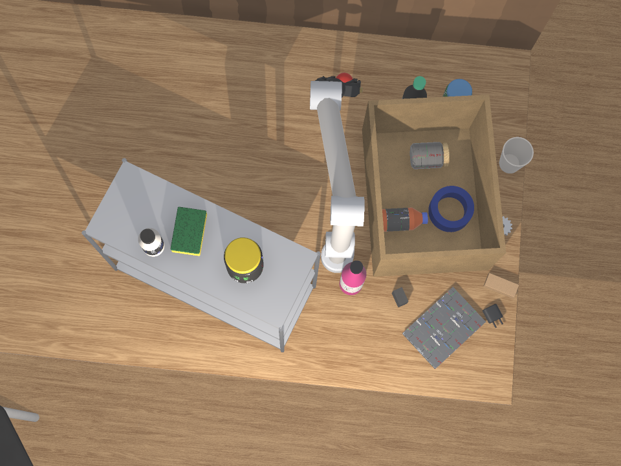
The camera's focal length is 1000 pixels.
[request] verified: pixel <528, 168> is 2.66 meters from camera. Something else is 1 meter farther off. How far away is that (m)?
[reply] That comes to 3.66 meters.
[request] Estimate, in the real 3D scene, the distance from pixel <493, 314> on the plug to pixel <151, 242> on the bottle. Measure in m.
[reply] Taking depth into account, pixel <493, 314> on the plug and pixel <151, 242> on the bottle are 0.71 meters apart.
